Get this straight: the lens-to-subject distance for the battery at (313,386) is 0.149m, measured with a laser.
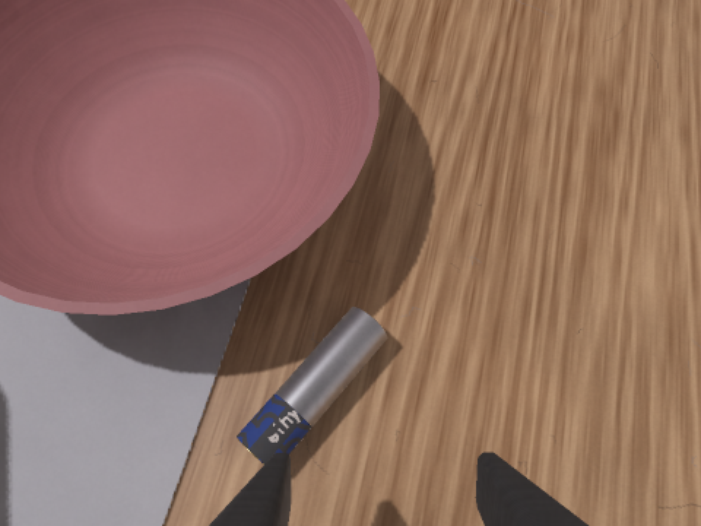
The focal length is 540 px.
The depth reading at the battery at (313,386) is 0.149m.
